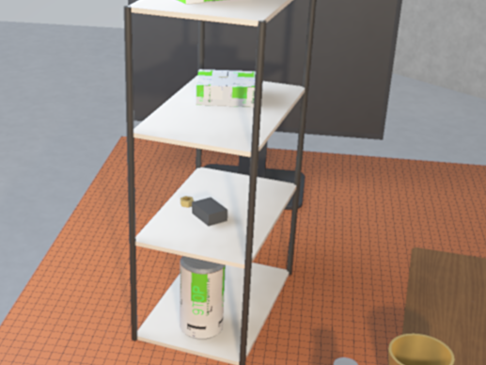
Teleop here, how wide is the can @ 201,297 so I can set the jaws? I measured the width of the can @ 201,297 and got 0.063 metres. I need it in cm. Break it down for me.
Physical span ≈ 6.3 cm, as given
No estimate is needed, so the answer is 6.3 cm.
